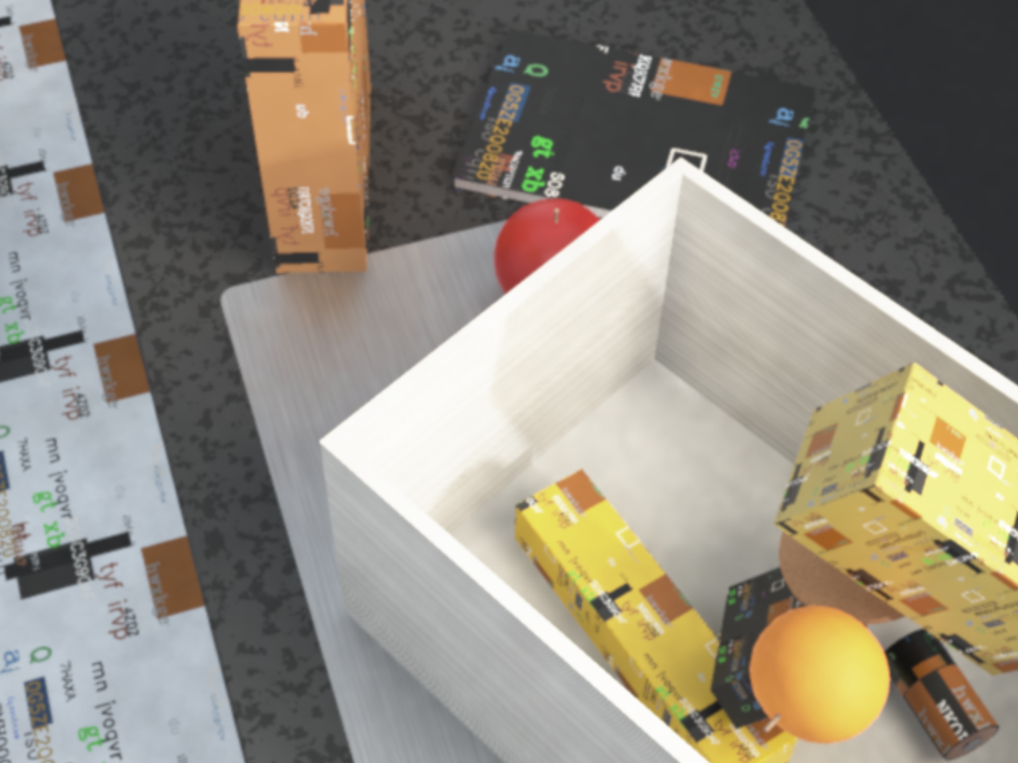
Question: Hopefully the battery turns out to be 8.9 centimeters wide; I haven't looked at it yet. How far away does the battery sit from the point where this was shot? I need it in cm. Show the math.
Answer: Actual span: about 3.2 cm
Edges: (912, 711), (964, 676)
Span in pixels = sqrt((964 - 912)^2 + (711 - 676)^2) = 63 px
Focal length: about 1590 px
Distance = focal length * actual span / span in pixels = 1590 * 3.2 / 63 = 80.8 cm
